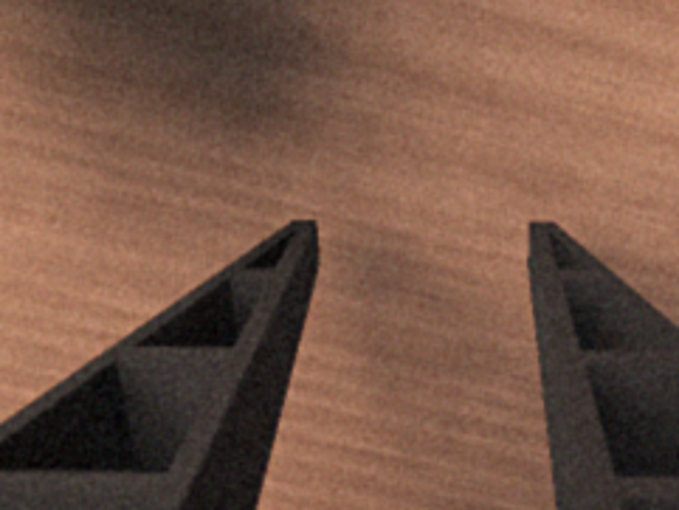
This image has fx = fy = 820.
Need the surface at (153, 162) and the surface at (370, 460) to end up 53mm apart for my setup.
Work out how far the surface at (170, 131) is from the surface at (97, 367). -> 71mm
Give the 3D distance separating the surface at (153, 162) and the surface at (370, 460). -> 88mm
